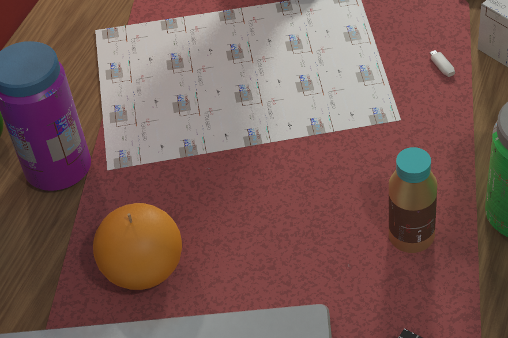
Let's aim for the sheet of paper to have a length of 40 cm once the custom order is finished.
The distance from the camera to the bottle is 96.7 cm.
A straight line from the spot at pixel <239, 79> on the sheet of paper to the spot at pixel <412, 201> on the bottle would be 29.8 cm long.
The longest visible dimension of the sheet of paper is 29.6 cm.
